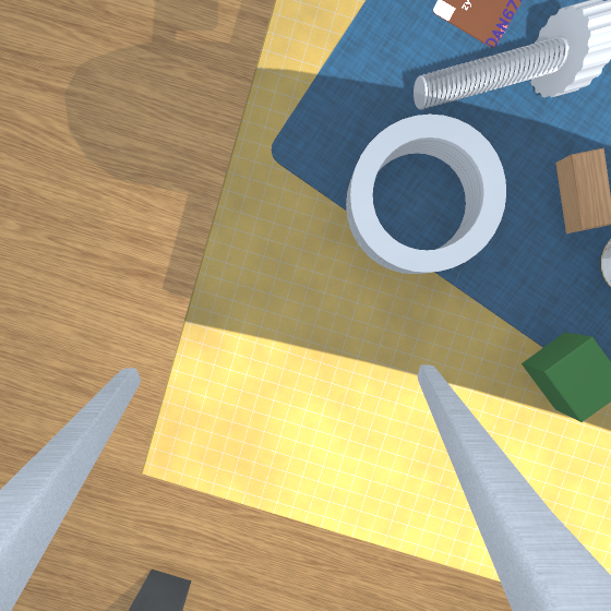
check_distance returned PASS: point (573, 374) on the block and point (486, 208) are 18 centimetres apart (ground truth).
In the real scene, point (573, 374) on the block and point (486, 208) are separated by 18 centimetres, point to point.
